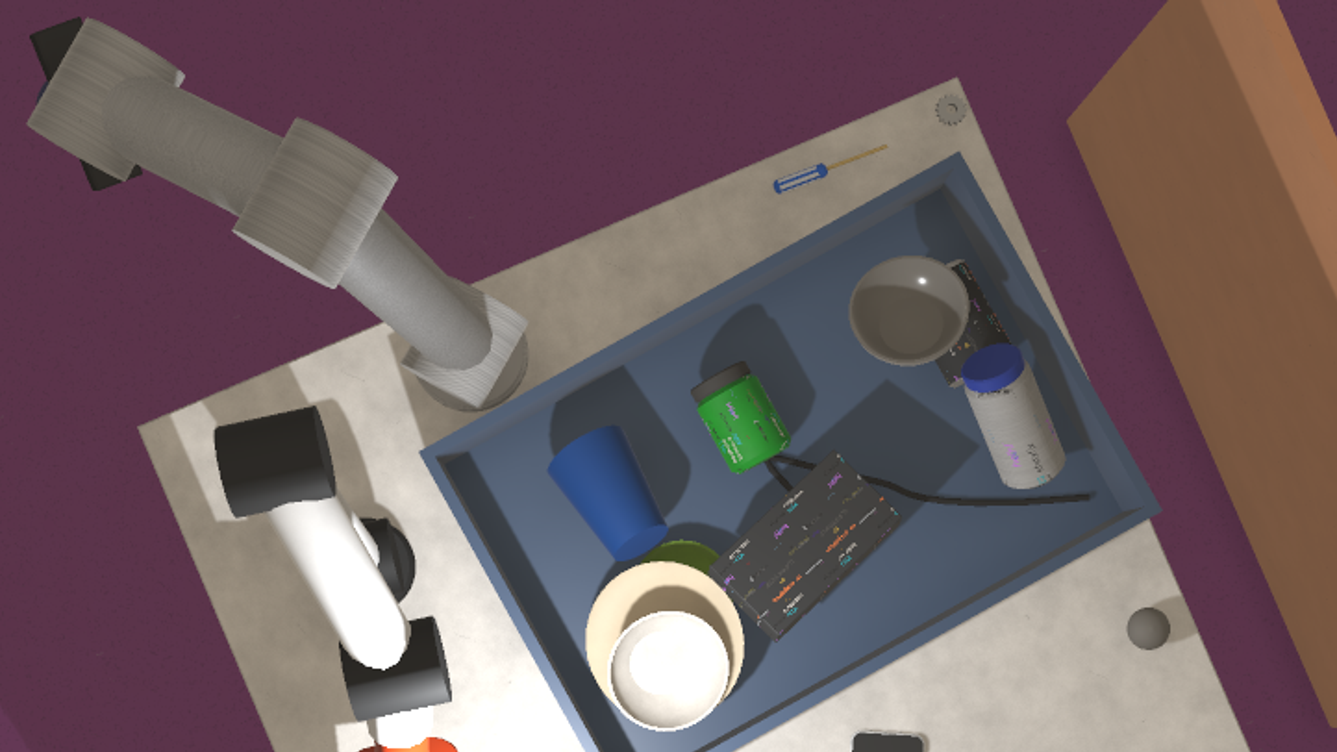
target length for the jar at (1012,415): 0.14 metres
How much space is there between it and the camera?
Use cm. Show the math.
True size ~ 14.9 cm
Opposite edges: (985, 349), (1040, 487)
Size in pixels = sqrt((1040 - 985)**2 + (487 - 349)**2) = 149 px
Focal length ~ 2530 px
Depth = focal length * true size / size in pixels = 2530 * 14.9 / 149 = 253.0 cm
